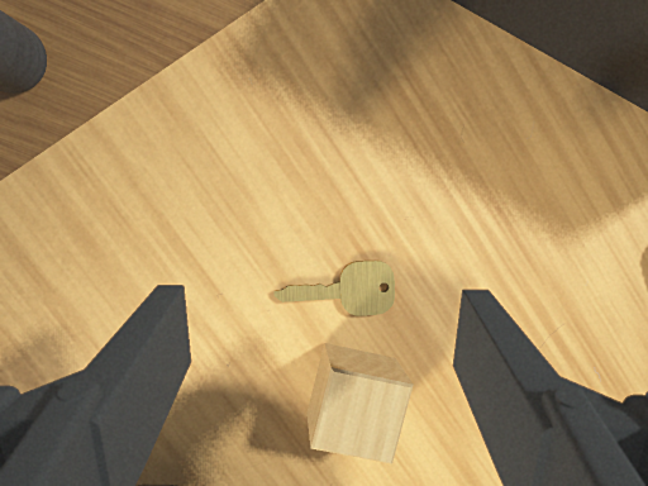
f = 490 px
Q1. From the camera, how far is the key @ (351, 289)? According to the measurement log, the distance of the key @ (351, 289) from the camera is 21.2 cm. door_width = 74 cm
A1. 21.2 cm.

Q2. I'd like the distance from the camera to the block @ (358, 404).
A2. 18.7 cm.

